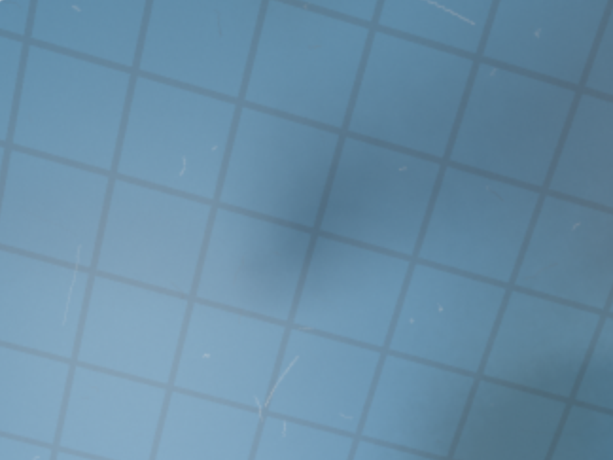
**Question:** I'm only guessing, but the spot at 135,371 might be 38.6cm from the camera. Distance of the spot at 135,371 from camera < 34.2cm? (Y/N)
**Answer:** Y

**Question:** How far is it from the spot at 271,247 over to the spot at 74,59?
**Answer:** ~7.7cm

